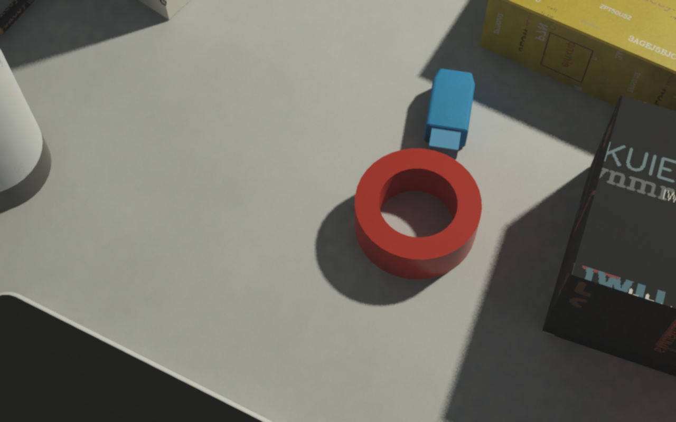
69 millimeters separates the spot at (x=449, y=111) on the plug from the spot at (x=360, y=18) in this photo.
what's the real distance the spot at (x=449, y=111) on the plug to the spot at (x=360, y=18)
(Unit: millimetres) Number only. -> 69
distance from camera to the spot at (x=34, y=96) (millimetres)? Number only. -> 410
